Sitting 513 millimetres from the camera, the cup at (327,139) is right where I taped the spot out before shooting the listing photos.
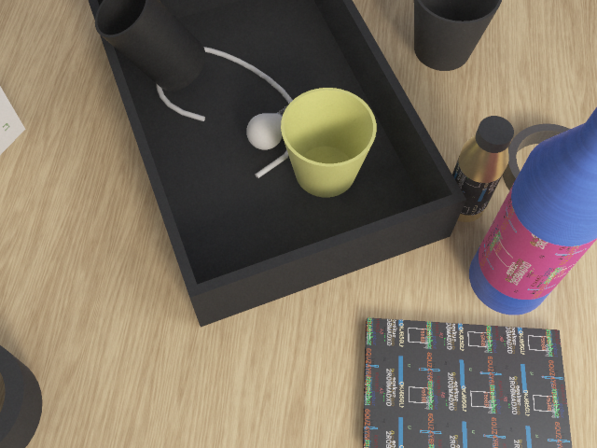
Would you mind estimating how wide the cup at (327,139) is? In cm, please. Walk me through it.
Depth ≈ 51.3 cm (given)
Endpoints: (288, 154), (375, 125)
Size in the image = √((375 − 288)² + (154 − 125)²) = 92 px
Focal length ≈ 700 px
Actual size = depth × size in the image ÷ focal length = 51.3 × 92 ÷ 700 = 6.7 cm
